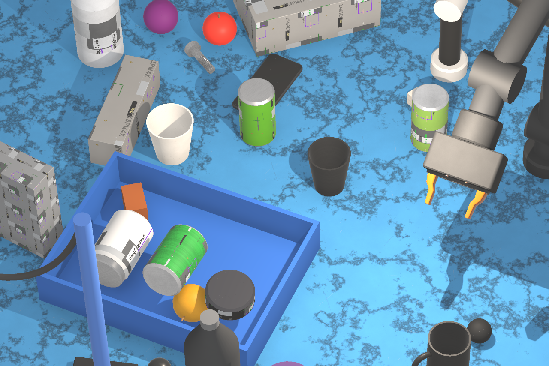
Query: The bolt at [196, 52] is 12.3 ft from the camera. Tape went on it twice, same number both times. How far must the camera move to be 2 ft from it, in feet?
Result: 10.3 ft
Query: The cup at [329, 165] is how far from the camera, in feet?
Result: ~11.8 ft
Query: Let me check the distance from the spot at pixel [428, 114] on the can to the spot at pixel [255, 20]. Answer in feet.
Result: ~1.1 ft
